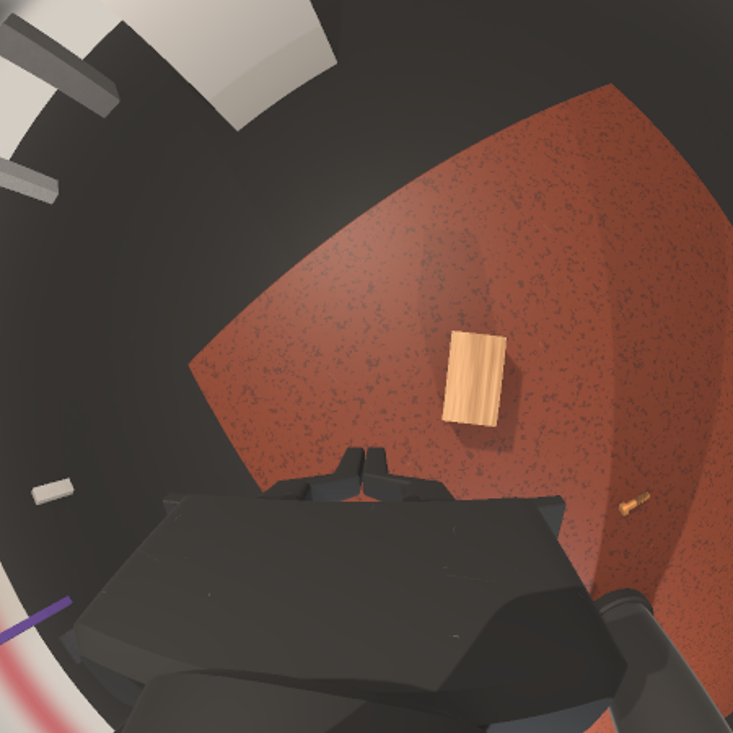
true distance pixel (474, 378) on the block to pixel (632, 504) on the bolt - 0.197 m
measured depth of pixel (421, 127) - 1.033 m
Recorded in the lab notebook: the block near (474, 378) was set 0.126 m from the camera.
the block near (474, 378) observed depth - 0.126 m
